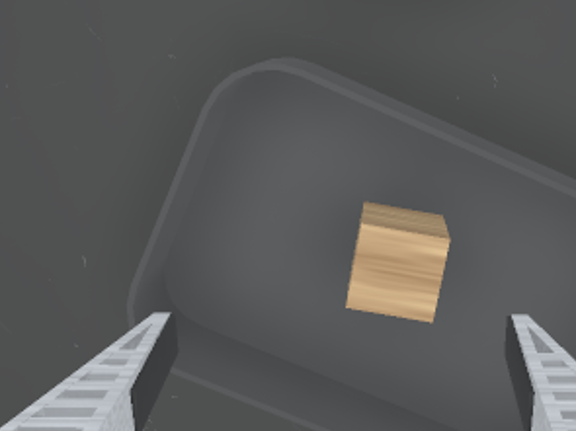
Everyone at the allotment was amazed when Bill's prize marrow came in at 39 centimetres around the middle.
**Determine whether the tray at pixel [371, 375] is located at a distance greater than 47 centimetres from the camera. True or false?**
false

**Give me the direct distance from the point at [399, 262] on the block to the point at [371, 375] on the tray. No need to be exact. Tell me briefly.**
8 centimetres or so.

